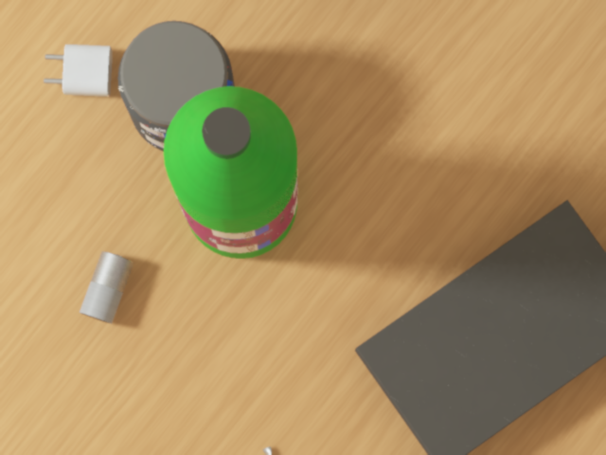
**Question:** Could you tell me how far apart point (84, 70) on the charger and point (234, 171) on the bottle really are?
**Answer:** Measured point to point, point (84, 70) on the charger and point (234, 171) on the bottle are 1ft apart.

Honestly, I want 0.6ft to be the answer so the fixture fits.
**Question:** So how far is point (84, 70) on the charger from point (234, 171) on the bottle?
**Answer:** The distance from point (84, 70) on the charger to point (234, 171) on the bottle is 1ft.

